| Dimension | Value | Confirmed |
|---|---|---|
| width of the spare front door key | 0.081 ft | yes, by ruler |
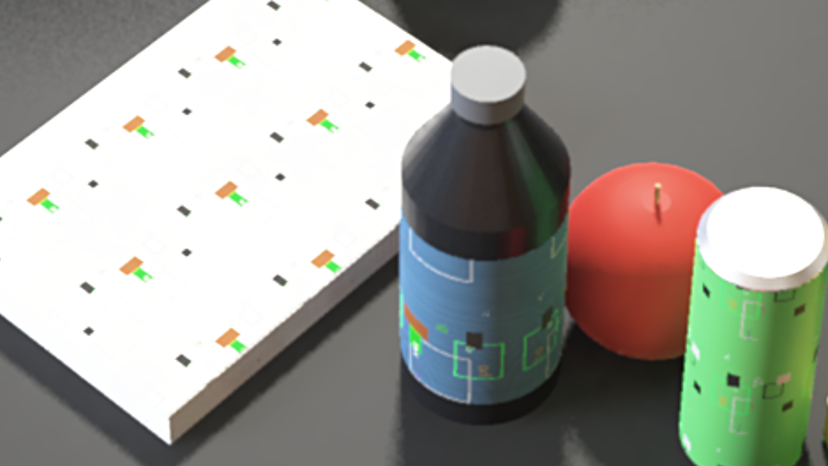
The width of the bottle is 0.2 ft.
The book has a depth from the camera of 4.8 ft.
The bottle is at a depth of 4.3 ft.
